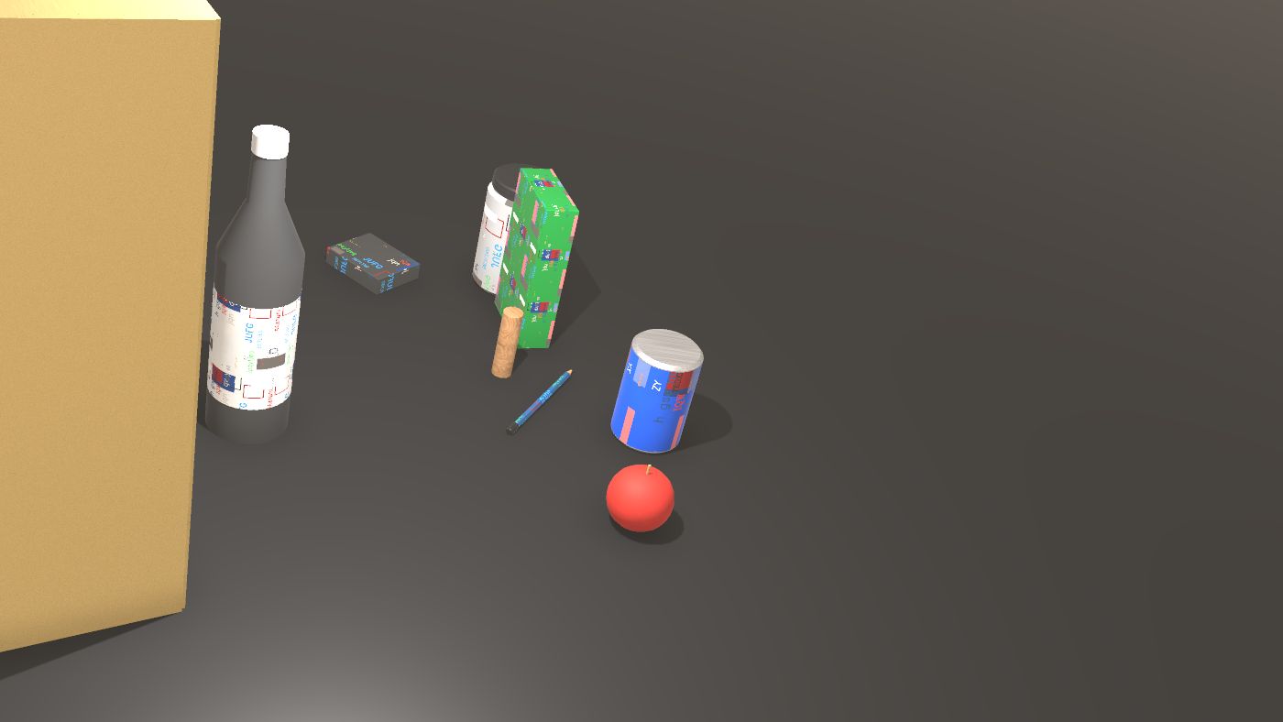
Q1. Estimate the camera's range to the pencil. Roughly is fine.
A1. 142 cm

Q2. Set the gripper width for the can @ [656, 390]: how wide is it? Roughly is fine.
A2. 7 cm

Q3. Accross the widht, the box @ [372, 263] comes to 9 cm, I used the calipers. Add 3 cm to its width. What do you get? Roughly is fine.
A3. 12 cm

